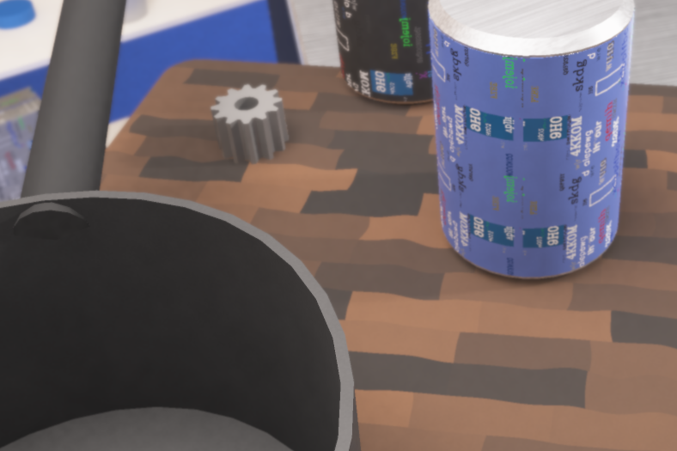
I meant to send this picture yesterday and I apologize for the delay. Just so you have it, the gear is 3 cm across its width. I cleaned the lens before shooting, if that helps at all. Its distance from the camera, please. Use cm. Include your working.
True span = 3.0 cm (given)
Edges: (215, 132), (284, 117)
Apparent span = sqrt((284 - 215)^2 + (132 - 117)^2) = 71 px
Focal length ≈ 960 px
Distance from the camera = focal length * true span / apparent span = 960 * 3.0 / 71 = 40.6 cm
